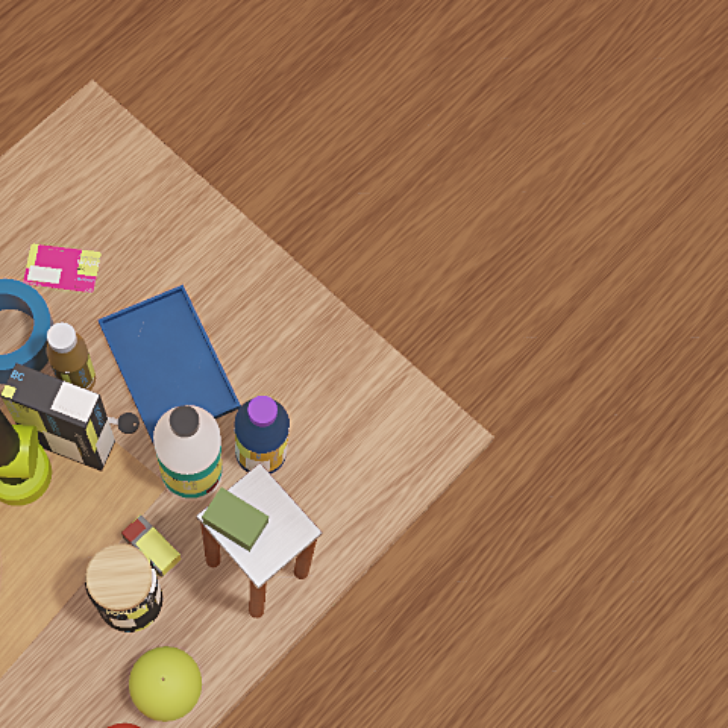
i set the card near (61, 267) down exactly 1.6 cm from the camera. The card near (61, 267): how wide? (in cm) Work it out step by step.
1.6 cm can't be right, so I'll go by the picture.
Distance: about 154.8 cm
Endpoints: (59, 287), (64, 248)
Size in the image = sqrt((64 - 59)^2 + (287 - 248)^2) = 39 px
Focal length: about 1280 px
Real size = distance * size in the image / focal length = 154.8 * 39 / 1280 = 4.7 cm
